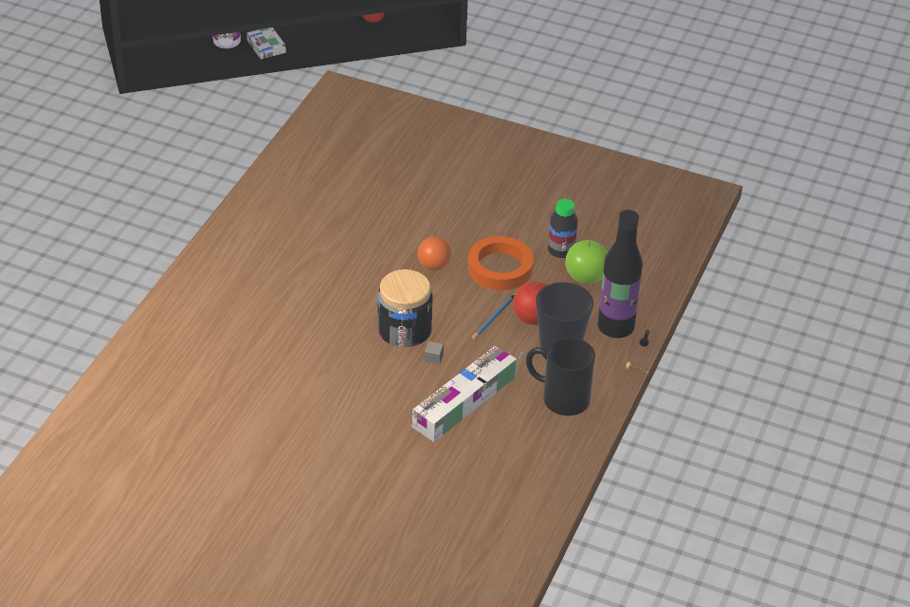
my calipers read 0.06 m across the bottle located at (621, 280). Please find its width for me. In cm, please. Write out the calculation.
Actual size ≈ 6.0 cm, as given
So the width is 6.0 cm.
